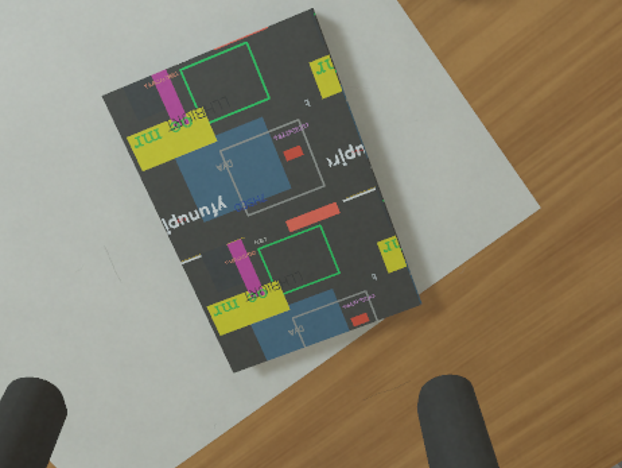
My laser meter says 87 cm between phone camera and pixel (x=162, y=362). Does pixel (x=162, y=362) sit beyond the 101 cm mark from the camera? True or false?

False.

